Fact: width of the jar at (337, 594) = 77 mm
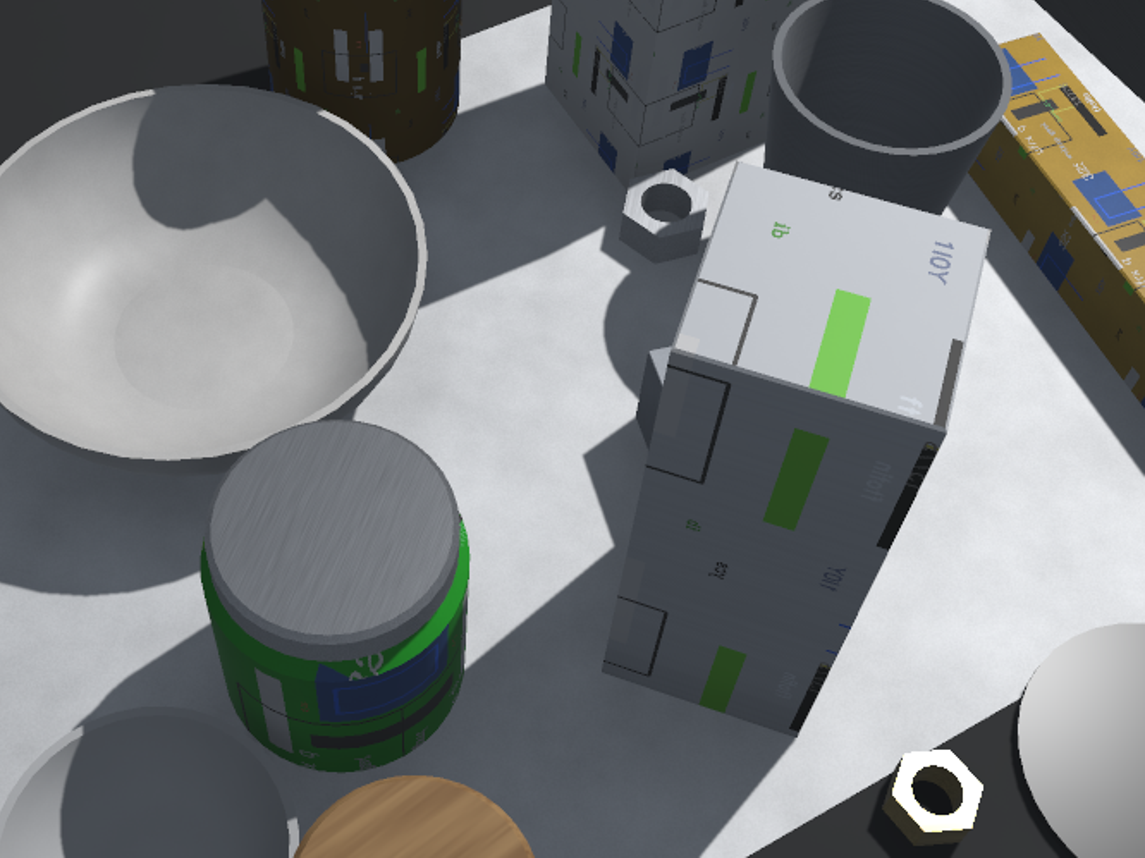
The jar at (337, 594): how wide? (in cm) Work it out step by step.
True span ≈ 7.7 cm (as stated)
No estimate is needed, so the answer is 7.7 cm.
